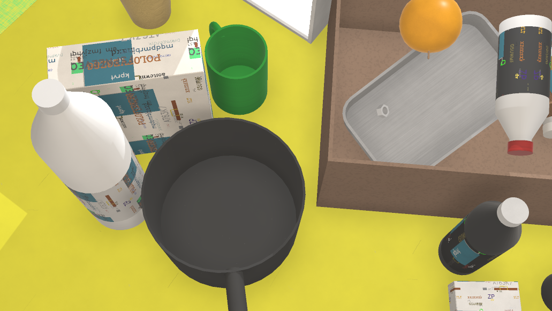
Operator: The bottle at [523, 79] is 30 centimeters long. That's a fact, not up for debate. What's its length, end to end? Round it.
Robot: The answer is 30 centimeters.
